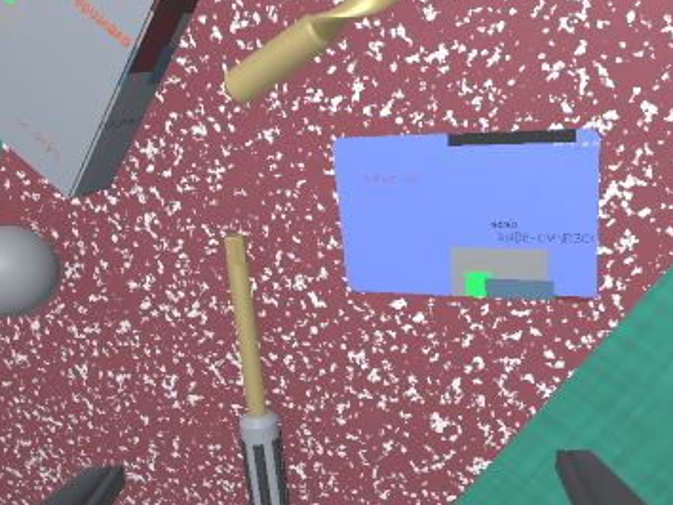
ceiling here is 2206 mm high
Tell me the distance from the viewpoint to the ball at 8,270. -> ~273 mm
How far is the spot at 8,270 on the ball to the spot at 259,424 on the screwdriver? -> ~111 mm
